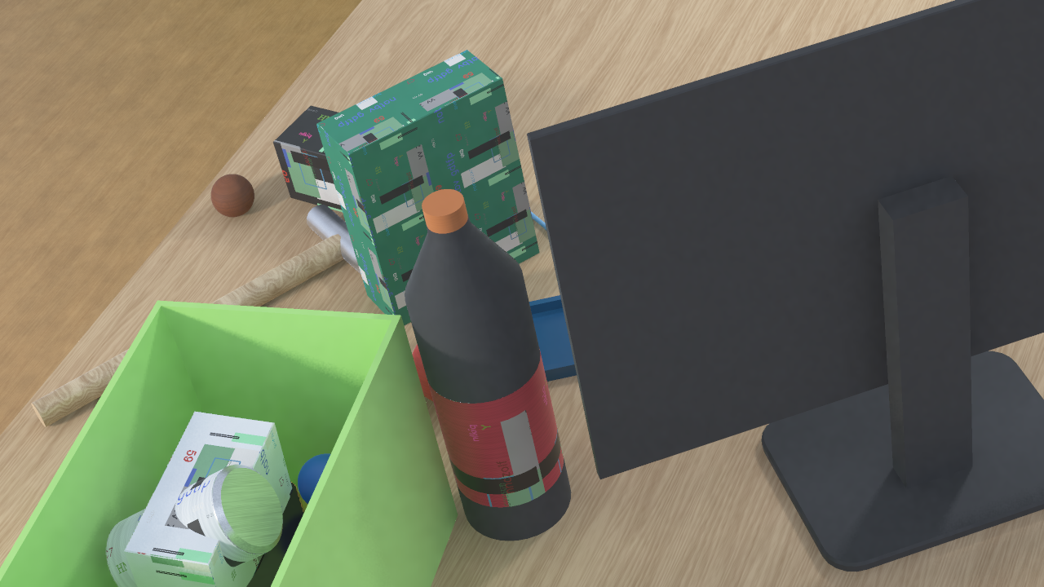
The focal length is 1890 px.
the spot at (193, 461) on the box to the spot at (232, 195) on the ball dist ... 0.54 m
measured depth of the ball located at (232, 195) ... 1.84 m
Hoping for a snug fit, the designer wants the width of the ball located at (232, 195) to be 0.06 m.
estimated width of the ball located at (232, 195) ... 0.04 m
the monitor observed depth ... 1.32 m
